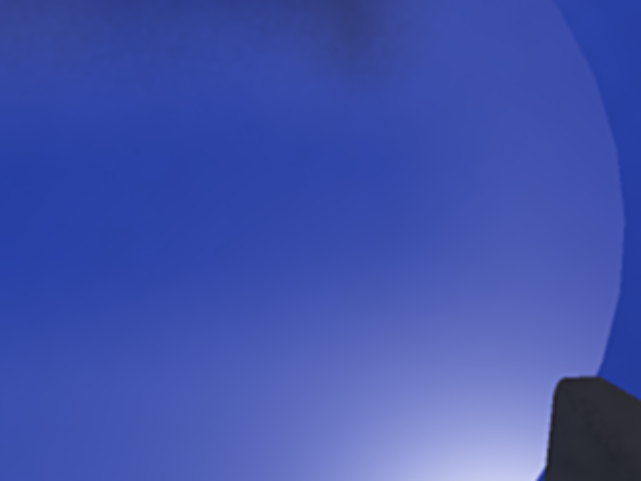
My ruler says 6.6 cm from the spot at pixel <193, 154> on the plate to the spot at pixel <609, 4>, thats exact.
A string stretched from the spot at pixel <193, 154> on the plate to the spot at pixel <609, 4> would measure 6.6 cm.
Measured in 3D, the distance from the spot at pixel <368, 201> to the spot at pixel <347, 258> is 1 cm.
